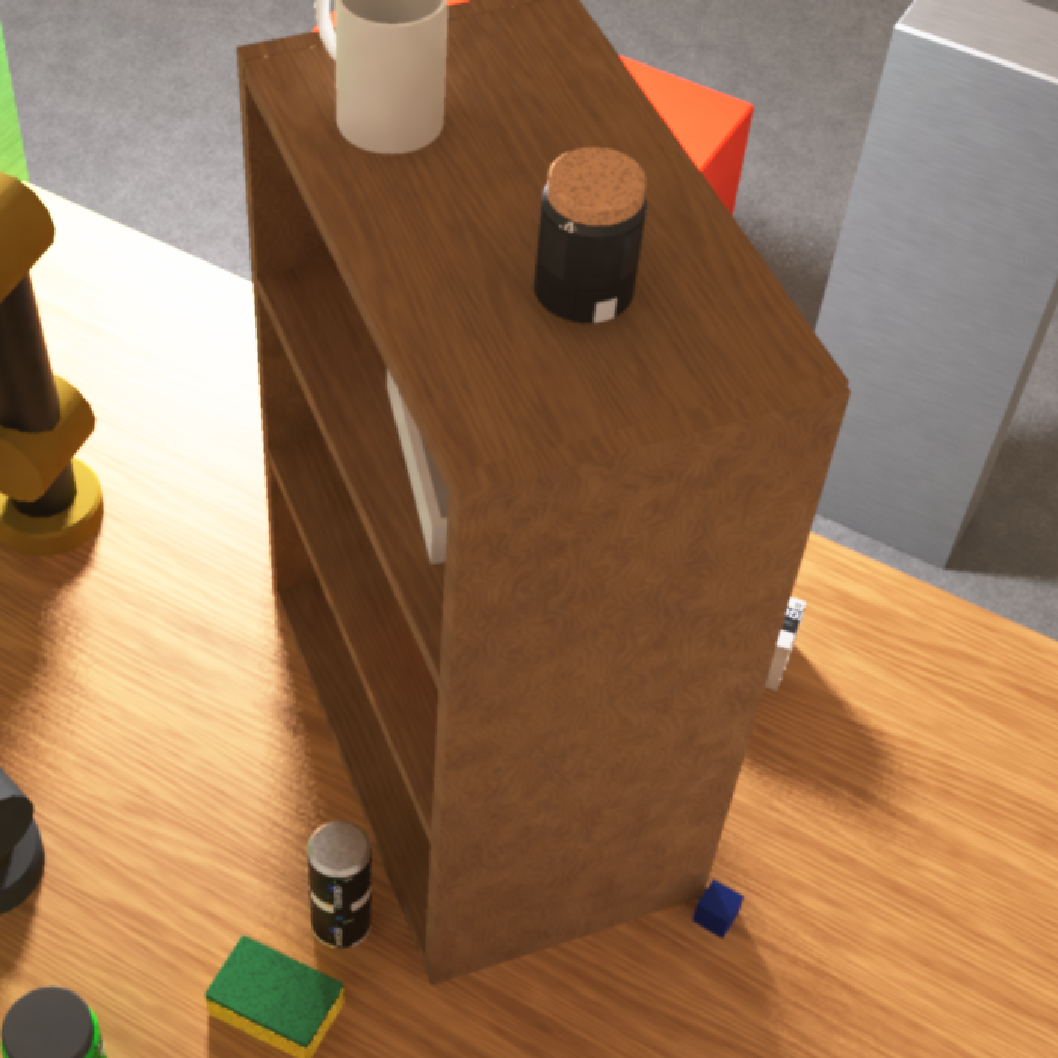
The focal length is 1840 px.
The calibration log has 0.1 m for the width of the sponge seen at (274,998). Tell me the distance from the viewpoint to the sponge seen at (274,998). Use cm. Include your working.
Physical span: about 10.0 cm (given)
Opposite edges: (255, 1035), (293, 958)
Span in the image = sqrt((293 - 255)^2 + (1035 - 958)^2) = 86 px
Distance = focal length * physical span / span in the image = 1840 * 10.0 / 86 = 214.0 cm
